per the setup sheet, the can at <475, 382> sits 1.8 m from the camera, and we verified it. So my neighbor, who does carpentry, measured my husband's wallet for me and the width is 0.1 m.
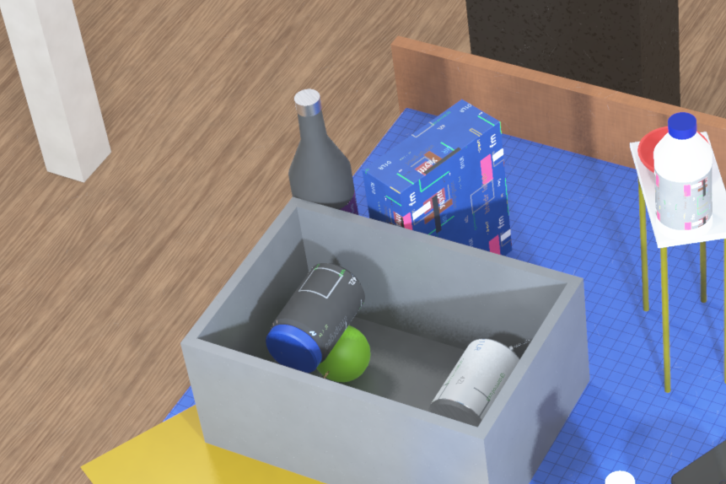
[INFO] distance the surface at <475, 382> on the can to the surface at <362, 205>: 0.3 m
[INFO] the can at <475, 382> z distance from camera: 1.8 m
